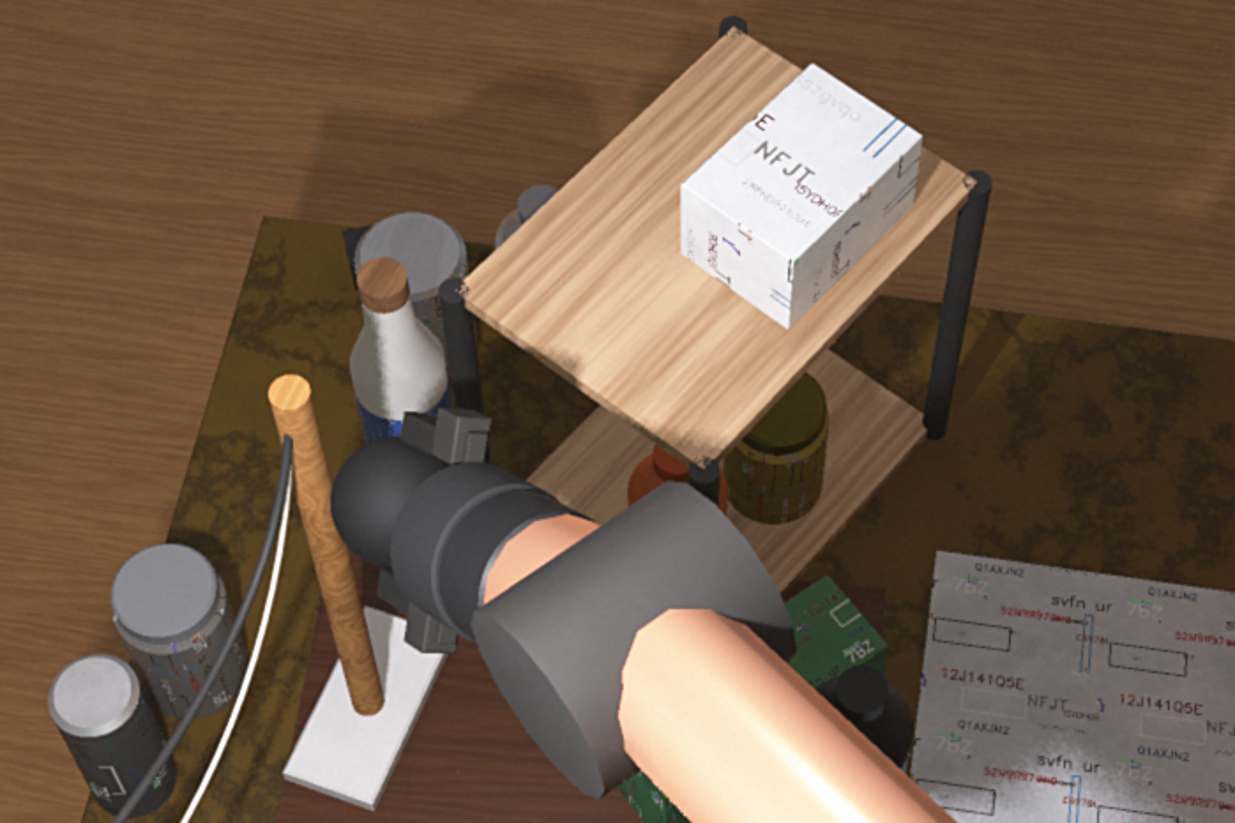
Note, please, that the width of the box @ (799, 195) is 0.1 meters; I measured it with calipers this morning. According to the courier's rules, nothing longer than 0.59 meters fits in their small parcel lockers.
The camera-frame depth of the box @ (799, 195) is 1.01 meters.
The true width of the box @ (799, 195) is 0.1 meters.
